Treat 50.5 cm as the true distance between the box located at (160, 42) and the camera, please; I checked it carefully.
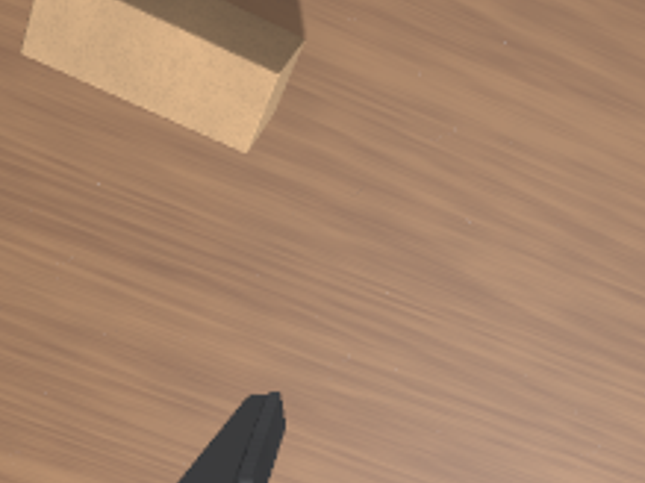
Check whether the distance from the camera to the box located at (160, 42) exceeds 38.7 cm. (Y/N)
Y
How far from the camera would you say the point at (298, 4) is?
53.5 cm
